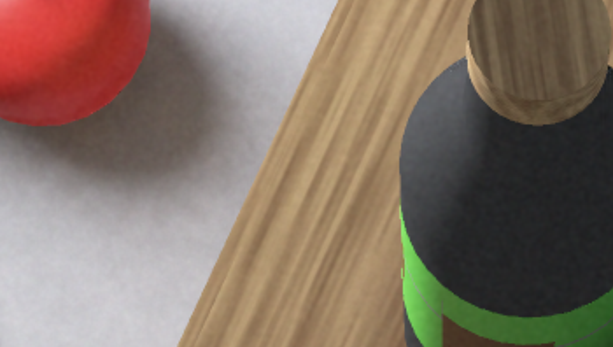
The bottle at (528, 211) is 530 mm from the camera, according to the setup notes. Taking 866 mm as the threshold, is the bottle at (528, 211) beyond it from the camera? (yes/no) no
